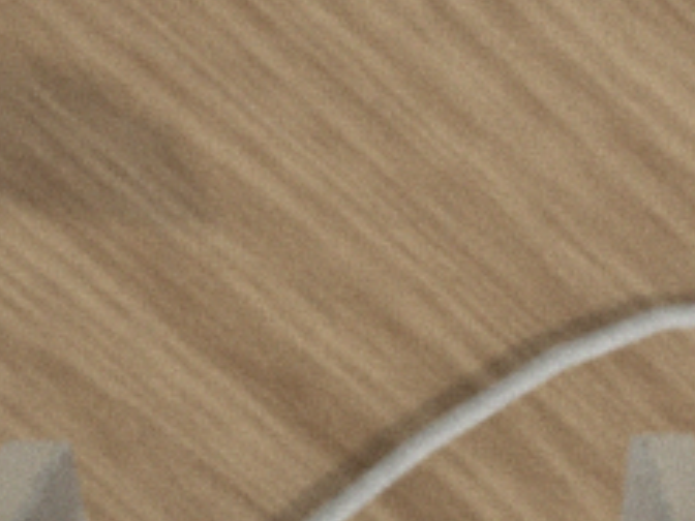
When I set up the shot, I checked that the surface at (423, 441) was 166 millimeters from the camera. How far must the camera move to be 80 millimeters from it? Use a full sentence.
That comes to 86 millimeters.
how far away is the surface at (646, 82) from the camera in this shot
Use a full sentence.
The distance between the lens and the surface at (646, 82) is 162 millimeters.
